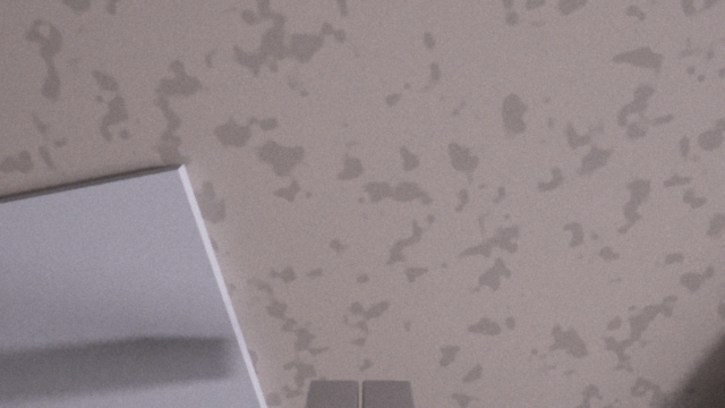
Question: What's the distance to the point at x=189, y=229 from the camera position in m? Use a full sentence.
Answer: Seen from the camera, the point at x=189, y=229 lies at a depth of 0.102 metres.

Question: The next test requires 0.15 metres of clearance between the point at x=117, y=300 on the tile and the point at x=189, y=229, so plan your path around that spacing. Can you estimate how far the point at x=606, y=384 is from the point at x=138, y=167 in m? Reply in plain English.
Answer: Straight-line distance, the point at x=138, y=167 to the point at x=606, y=384: 0.109 metres.

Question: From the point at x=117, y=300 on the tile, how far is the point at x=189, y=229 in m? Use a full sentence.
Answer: In the real scene, the point at x=117, y=300 on the tile and the point at x=189, y=229 are separated by 0.023 metres, point to point.

